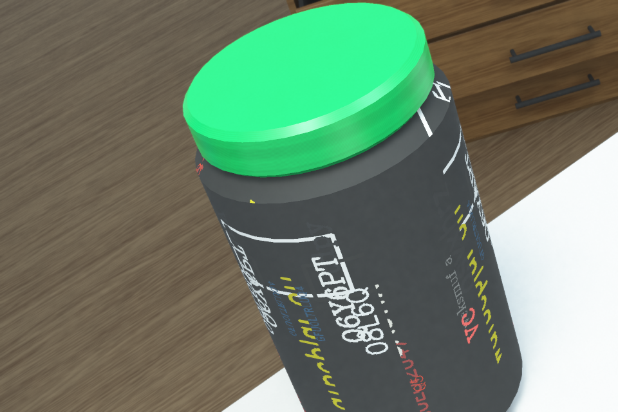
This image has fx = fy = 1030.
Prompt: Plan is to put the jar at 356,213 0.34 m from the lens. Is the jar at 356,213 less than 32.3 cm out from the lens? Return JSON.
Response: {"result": true}

